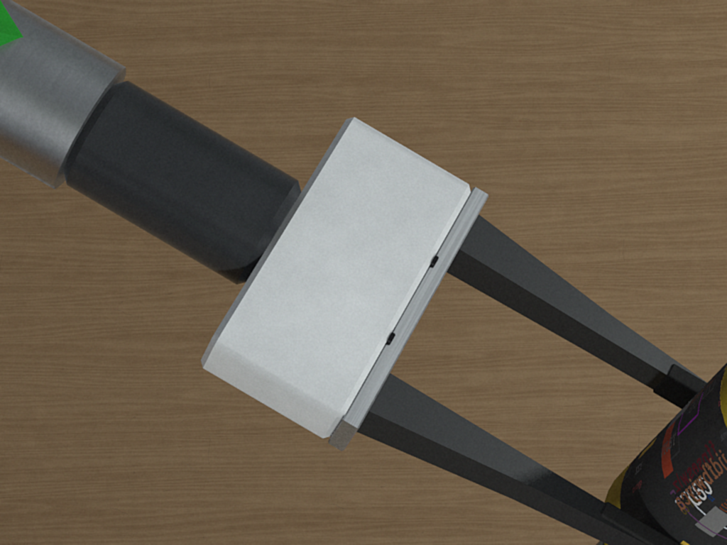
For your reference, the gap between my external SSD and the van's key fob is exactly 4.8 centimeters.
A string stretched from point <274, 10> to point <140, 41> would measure 12.5 centimeters.
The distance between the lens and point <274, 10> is 219 centimeters.
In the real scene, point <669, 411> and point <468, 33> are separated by 40.4 centimeters, point to point.
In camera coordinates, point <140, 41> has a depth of 217.5 centimeters.
